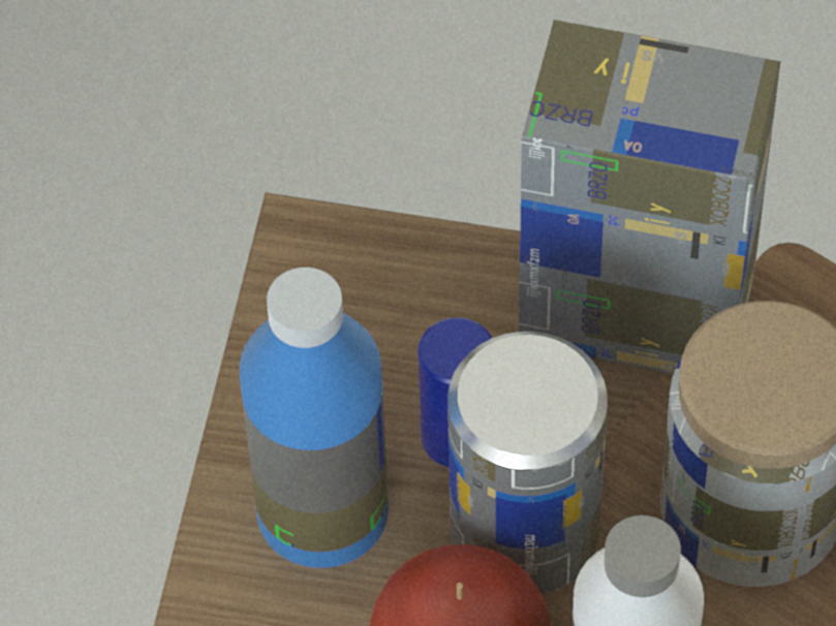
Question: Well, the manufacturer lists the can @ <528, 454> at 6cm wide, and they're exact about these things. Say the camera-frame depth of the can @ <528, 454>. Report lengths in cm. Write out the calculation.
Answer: True size ~ 6.0 cm (your figure)
Edge pixels: (450, 462), (604, 462)
Size in the image = 604 - 450 = 154 px
Focal length ~ 3420 px
Distance from the camera = focal length * true size / size in the image = 3420 * 6.0 / 154 = 133.2 cm
